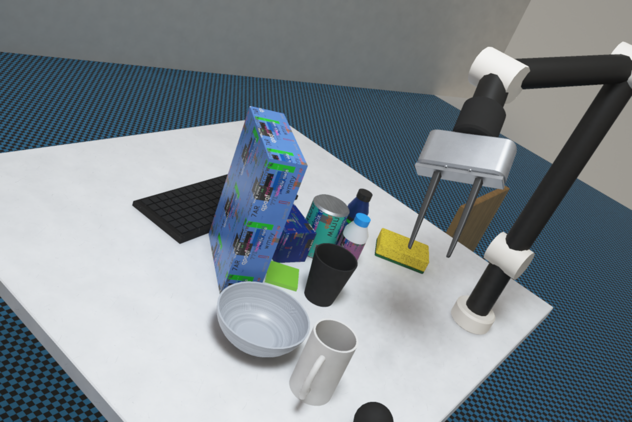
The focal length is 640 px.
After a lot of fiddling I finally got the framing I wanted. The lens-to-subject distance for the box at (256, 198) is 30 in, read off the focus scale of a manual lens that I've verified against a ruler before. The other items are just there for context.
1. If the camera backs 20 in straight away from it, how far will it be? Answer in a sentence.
That comes to 50 in.
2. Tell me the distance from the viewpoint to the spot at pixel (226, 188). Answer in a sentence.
Along the camera's viewing axis, the spot at pixel (226, 188) is 35 in out.
